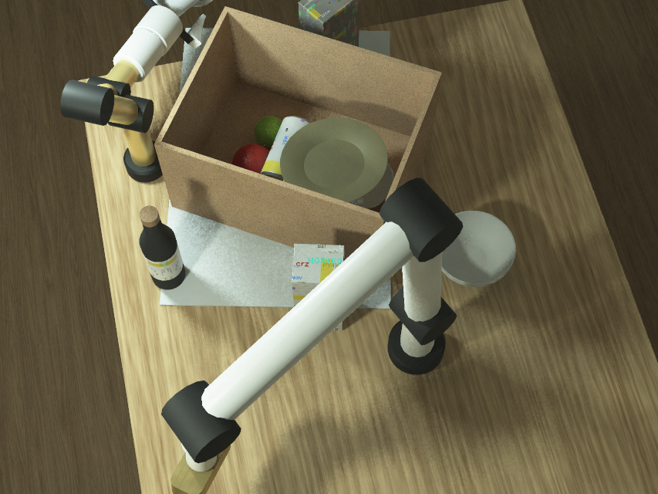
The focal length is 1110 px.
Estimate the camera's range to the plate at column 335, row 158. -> about 193 cm
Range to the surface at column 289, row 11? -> about 318 cm
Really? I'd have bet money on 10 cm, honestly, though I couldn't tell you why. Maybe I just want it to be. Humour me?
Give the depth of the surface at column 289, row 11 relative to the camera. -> about 318 cm
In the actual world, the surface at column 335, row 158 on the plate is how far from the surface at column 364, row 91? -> about 16 cm
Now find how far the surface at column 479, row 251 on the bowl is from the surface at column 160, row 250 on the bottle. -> about 57 cm
